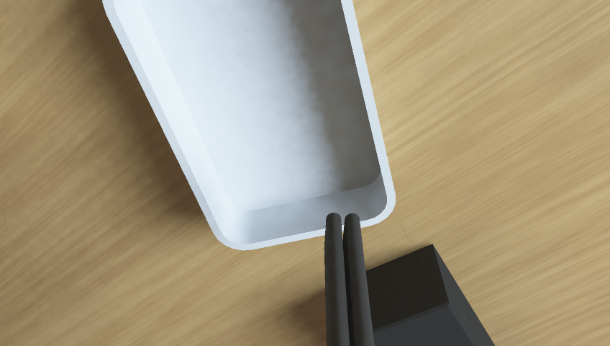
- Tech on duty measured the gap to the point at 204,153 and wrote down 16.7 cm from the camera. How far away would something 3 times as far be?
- That would be 50.1 cm.
